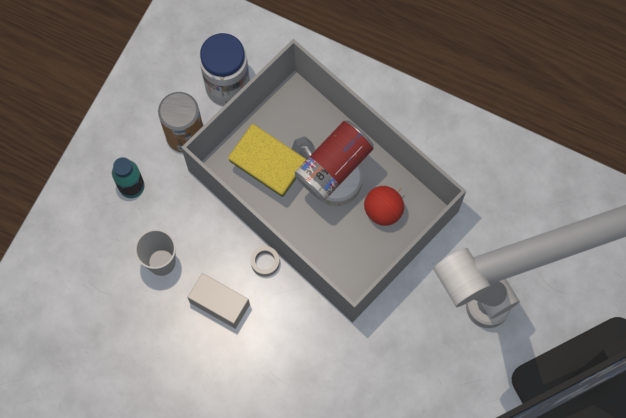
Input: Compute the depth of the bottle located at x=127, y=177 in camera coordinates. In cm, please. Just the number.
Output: 210
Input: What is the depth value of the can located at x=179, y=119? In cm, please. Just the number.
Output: 209
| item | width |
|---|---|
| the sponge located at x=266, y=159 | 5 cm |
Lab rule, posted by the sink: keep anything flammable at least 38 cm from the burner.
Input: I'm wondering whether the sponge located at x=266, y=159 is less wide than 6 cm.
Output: Yes
